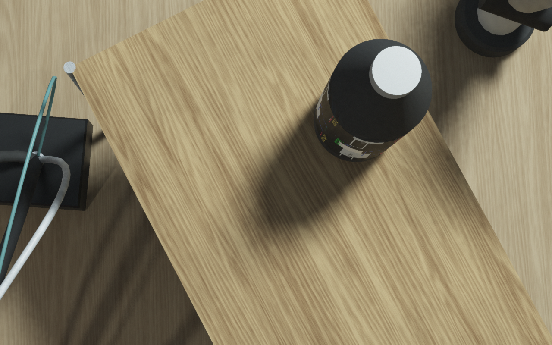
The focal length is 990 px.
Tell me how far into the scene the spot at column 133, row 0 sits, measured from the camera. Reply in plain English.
In camera coordinates, the spot at column 133, row 0 has a depth of 1.1m.
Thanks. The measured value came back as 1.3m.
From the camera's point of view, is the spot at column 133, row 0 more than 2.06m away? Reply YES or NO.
NO.
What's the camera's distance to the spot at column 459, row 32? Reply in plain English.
The spot at column 459, row 32 is at a depth of 1.31m.
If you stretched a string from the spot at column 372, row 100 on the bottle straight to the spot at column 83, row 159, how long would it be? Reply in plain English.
Going straight from the spot at column 372, row 100 on the bottle to the spot at column 83, row 159 covers 0.58m.
